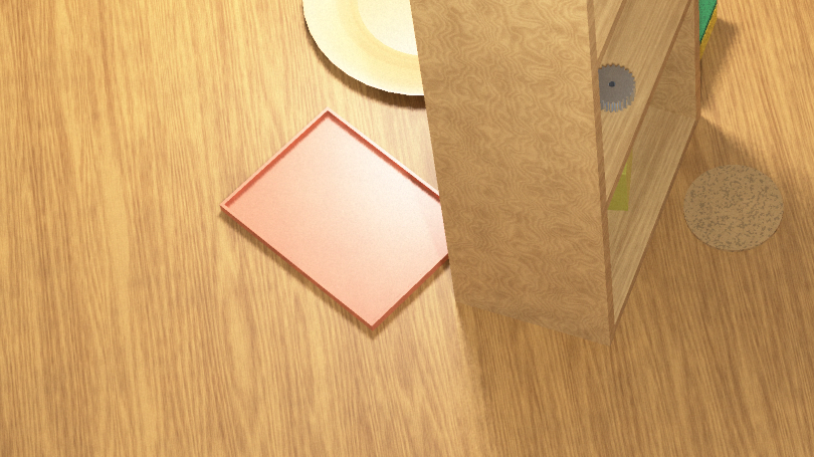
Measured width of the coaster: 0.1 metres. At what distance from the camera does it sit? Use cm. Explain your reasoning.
True size = 10.0 cm (from the question)
Edge pixels: (683, 208), (782, 208)
Size in the image = 782 - 683 = 99 px
Focal length ≈ 3110 px
Distance = focal length × true size / size in the image = 3110 × 10.0 / 99 = 314.1 cm
